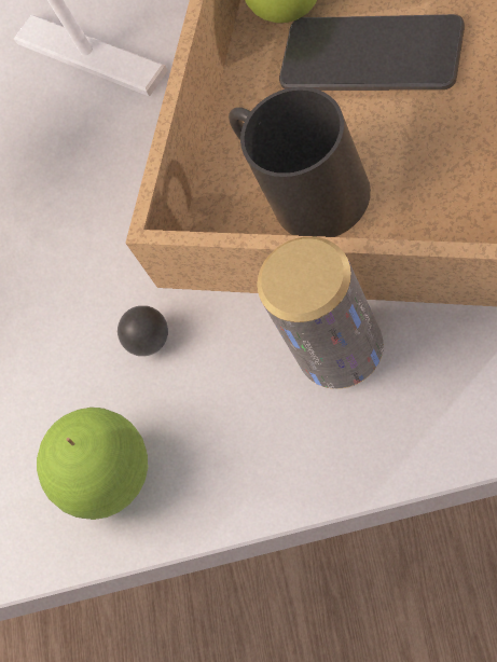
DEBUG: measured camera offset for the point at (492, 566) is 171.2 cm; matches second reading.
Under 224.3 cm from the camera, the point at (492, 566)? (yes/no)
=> yes
